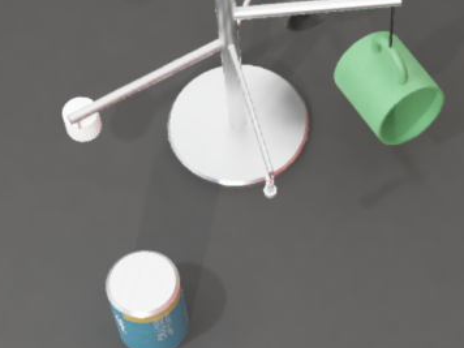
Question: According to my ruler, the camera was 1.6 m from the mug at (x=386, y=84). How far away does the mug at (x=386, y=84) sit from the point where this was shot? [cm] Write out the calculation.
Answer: Depth ≈ 160.0 cm, as given
No estimate is needed, so the answer is 160.0 cm.
